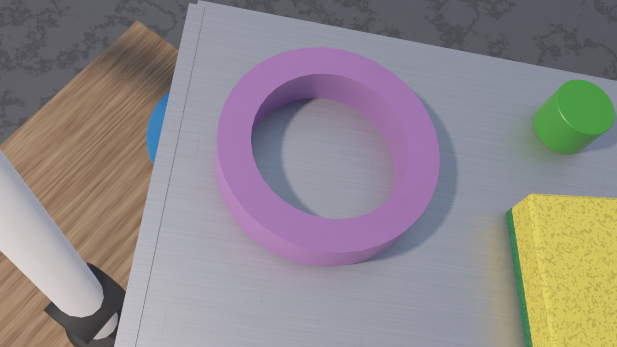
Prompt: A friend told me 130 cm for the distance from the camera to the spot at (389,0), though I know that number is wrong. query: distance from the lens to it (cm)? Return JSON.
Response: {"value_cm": 203.4}

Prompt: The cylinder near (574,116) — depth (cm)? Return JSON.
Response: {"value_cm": 33.1}

